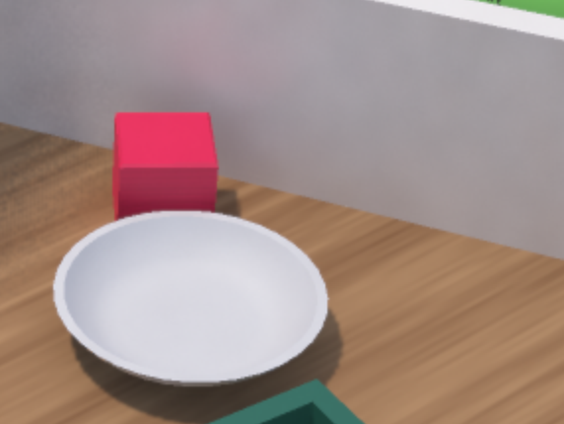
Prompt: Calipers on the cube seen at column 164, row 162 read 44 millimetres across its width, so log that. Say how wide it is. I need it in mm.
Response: 44

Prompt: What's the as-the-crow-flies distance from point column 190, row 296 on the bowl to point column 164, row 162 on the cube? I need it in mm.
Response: 58

